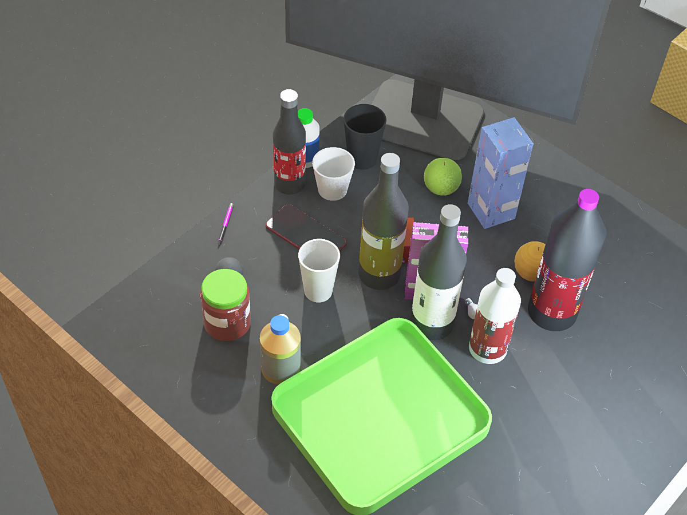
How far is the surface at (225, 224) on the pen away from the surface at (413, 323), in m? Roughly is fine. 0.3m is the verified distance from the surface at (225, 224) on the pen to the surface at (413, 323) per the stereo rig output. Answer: 0.3m
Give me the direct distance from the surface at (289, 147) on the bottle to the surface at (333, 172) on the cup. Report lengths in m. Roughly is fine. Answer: 0.1m
